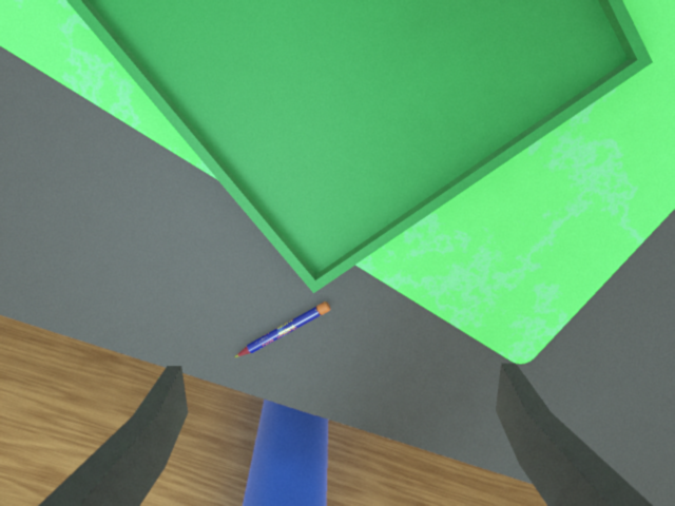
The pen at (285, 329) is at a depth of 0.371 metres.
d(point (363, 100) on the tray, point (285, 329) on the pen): 0.165 metres
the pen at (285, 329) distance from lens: 0.371 metres
